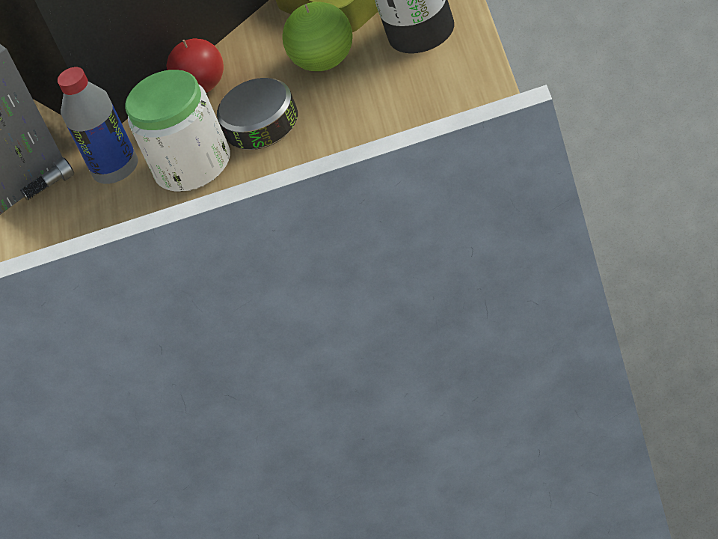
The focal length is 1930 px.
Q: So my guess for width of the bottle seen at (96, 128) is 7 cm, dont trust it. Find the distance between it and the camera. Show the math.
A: Physical span ≈ 5.4 cm
Edge pixels: (71, 136), (116, 113)
Span in pixels = √((116 - 71)² + (136 - 113)²) = 51 px
Distance = focal length × physical span / span in pixels = 1930 × 5.4 / 51 = 204.4 cm
